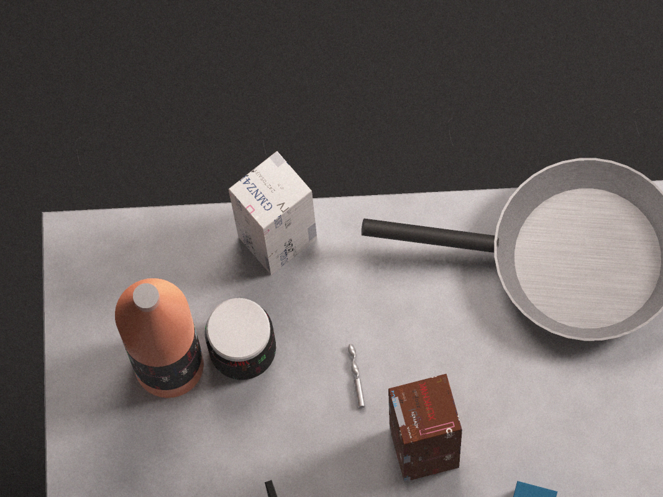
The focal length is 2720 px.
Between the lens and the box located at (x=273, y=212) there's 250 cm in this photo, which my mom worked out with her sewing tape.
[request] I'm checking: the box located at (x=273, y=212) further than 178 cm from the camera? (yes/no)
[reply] yes
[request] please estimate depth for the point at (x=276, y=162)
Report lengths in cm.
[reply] roughly 251 cm
